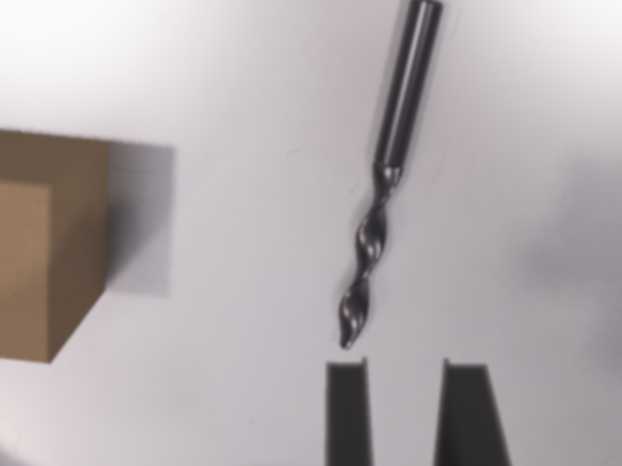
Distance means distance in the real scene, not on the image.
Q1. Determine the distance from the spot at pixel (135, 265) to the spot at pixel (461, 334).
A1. Roughly 10.6 centimeters.

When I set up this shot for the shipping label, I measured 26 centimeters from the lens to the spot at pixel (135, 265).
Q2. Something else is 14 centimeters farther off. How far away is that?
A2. 40 centimeters.

